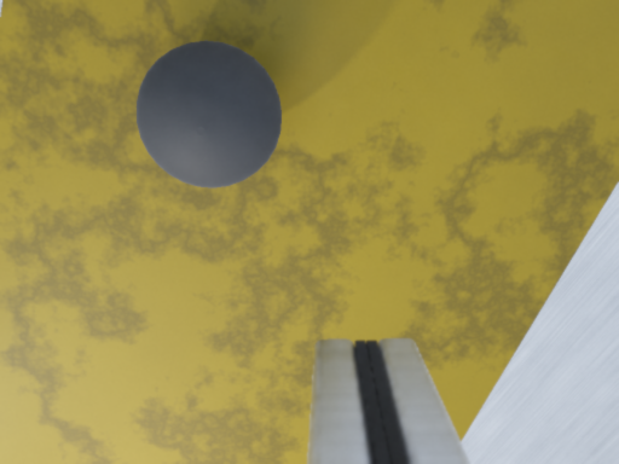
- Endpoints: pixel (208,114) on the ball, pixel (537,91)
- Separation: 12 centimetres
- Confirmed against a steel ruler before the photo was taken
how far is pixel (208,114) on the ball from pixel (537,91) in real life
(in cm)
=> 12 centimetres
